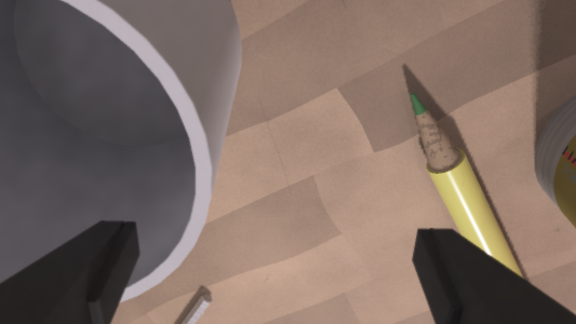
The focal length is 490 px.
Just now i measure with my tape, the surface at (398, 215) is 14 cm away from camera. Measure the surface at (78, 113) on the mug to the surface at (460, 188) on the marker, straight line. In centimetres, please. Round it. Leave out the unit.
10
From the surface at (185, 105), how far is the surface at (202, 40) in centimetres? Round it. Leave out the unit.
2
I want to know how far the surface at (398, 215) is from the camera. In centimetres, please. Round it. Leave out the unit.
14
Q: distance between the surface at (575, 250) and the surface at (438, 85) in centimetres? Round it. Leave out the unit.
7
